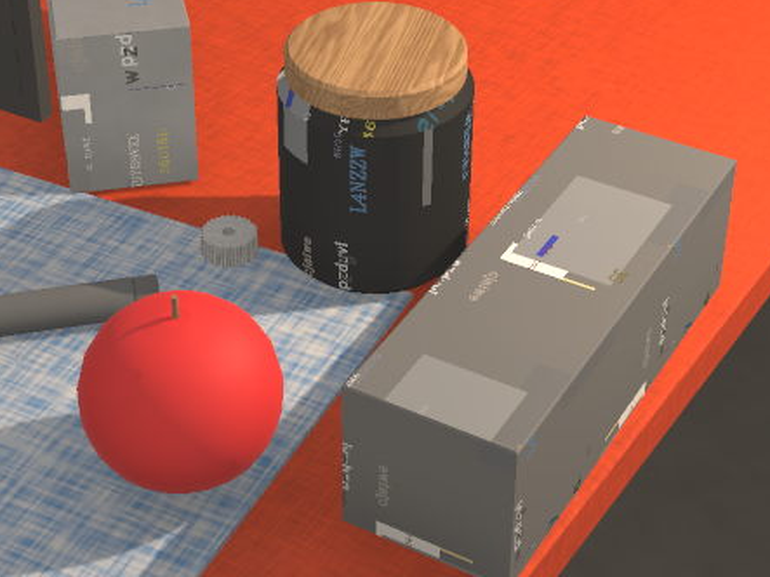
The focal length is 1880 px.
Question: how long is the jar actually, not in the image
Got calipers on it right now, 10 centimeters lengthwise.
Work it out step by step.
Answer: True size ≈ 10.0 cm (from the question)
No estimate is needed, so the answer is 10.0 cm.
